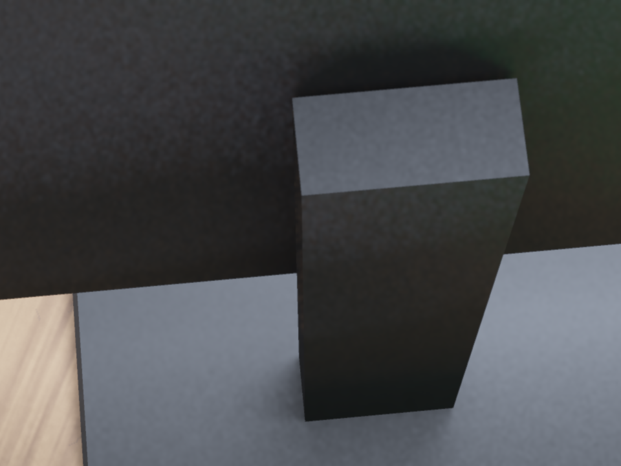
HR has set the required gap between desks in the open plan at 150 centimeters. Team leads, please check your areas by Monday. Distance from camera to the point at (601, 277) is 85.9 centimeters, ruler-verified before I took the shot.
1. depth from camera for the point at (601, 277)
Relative to the camera, the point at (601, 277) sits at a depth of 85.9 centimeters.
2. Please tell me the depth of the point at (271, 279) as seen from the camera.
The camera sees the point at (271, 279) at a depth of 85.9 centimeters.
